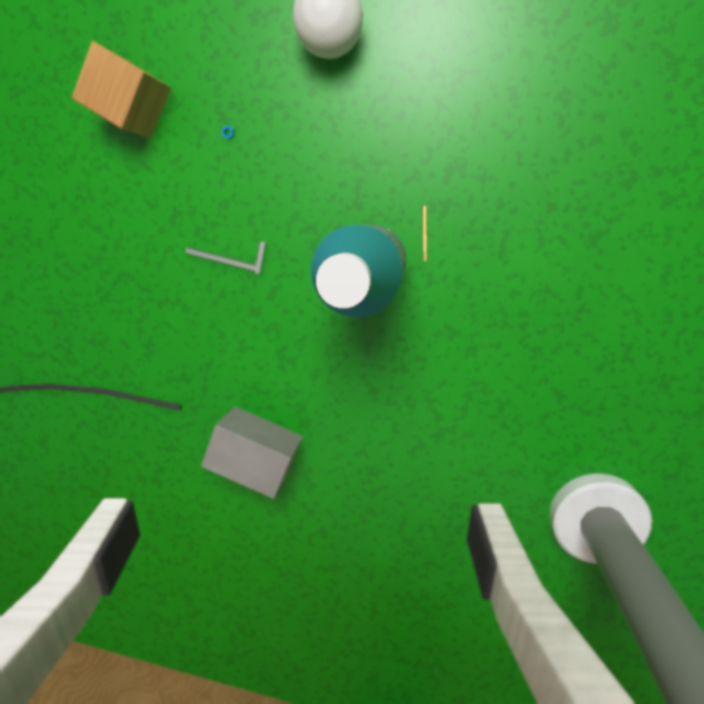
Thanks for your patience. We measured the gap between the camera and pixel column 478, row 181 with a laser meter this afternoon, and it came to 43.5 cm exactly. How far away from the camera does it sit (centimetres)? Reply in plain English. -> The z-distance from the camera to pixel column 478, row 181 is 43.5 cm.
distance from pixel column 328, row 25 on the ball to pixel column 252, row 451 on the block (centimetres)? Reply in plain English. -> A straight line from pixel column 328, row 25 on the ball to pixel column 252, row 451 on the block would be 36.7 cm long.
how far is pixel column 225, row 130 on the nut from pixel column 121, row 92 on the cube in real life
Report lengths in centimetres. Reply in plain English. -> In the real scene, pixel column 121, row 92 on the cube and pixel column 225, row 130 on the nut are separated by 8.8 cm, point to point.
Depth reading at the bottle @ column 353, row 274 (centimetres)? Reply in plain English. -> The camera is separated from the bottle @ column 353, row 274 by 27.6 cm.
